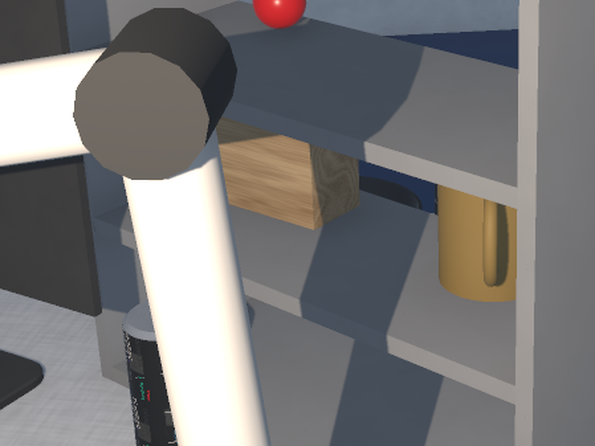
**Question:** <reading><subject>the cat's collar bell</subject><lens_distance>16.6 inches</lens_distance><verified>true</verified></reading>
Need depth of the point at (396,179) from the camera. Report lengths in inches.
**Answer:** Maybe 140.2 inches.

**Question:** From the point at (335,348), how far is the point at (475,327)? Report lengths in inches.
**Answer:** The distance is about 11.3 inches.

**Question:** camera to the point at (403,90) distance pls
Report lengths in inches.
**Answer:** I'd say 43.9 inches.

